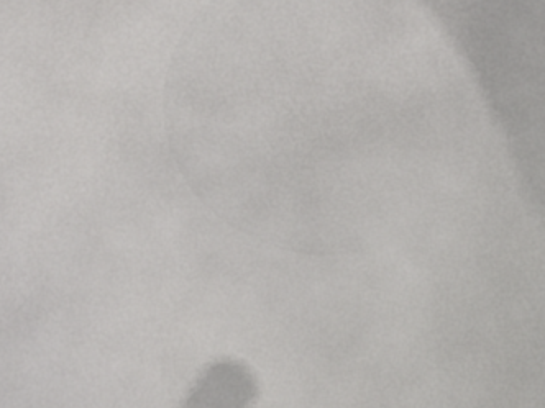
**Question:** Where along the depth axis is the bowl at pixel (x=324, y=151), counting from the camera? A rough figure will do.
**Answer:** 19 cm

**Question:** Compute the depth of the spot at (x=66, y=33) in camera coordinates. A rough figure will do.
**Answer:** 17 cm

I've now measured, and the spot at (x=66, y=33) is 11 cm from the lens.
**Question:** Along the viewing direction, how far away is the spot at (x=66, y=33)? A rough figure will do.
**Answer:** 11 cm

